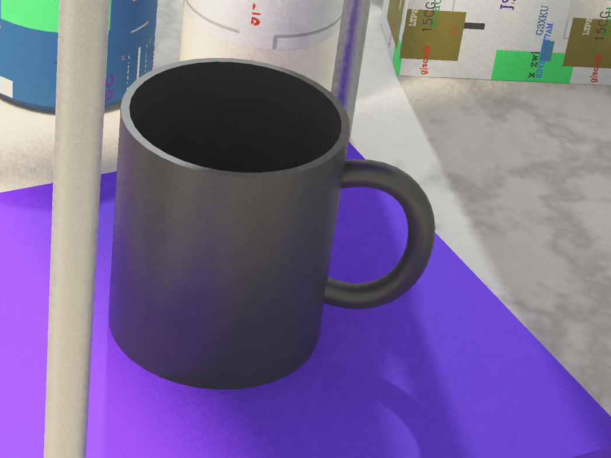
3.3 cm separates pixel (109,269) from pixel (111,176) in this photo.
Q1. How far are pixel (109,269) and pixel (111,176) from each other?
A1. 3.3 cm

